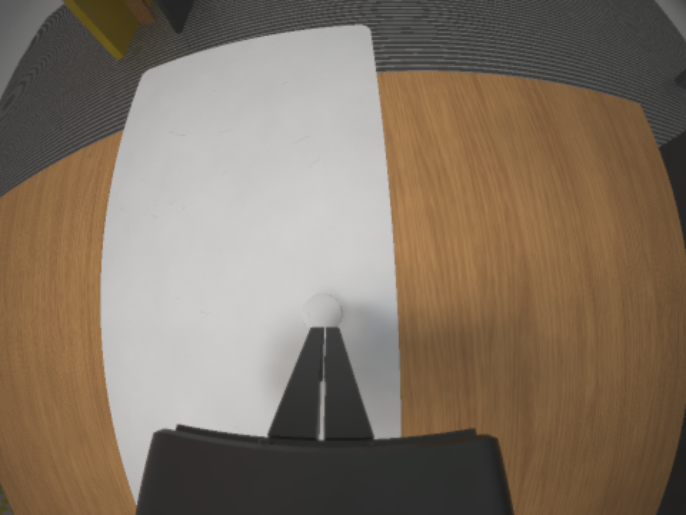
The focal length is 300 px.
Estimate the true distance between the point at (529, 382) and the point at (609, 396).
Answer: 8.1cm
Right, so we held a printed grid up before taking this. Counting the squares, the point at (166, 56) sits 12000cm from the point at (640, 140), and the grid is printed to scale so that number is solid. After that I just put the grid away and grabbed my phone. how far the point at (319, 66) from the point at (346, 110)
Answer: 4.7cm
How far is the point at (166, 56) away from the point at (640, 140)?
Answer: That 12000cm doesn't fit this picture. I'd estimate 206.8cm.
